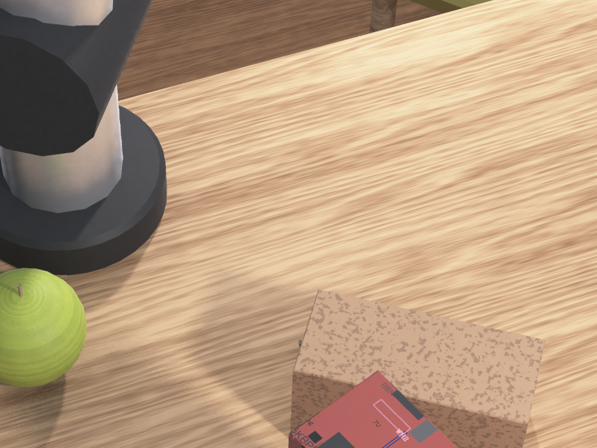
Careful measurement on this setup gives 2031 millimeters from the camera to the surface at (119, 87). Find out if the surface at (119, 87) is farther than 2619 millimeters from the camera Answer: no
